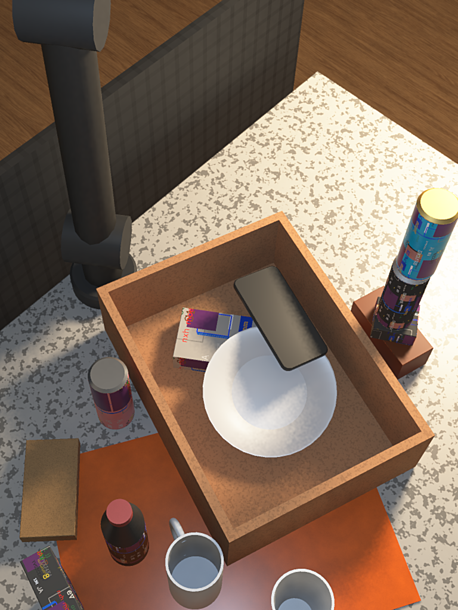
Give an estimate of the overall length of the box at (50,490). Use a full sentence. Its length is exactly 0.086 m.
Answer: The overall length of the box at (50,490) works out to 0.086 m.
